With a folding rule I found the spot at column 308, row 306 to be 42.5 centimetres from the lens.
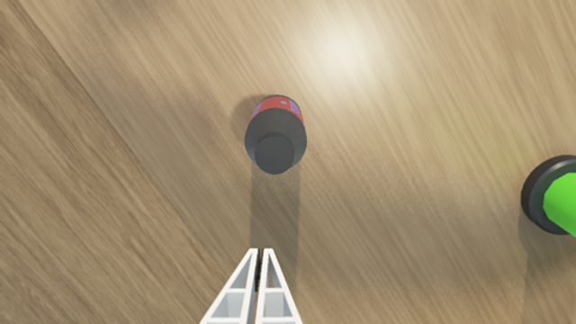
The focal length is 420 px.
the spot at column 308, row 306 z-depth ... 42.5 centimetres
